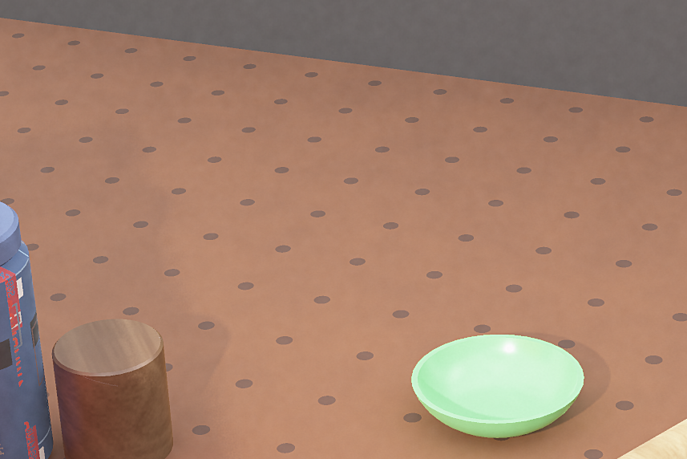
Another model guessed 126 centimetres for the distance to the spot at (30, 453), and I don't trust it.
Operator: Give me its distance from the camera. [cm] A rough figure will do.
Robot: 107 centimetres.
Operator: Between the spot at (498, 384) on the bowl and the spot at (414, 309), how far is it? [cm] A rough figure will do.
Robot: About 10 centimetres, straight-line.
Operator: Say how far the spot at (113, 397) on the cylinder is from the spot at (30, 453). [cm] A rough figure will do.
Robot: ~5 centimetres
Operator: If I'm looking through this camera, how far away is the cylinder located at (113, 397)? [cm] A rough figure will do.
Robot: Maybe 105 centimetres.
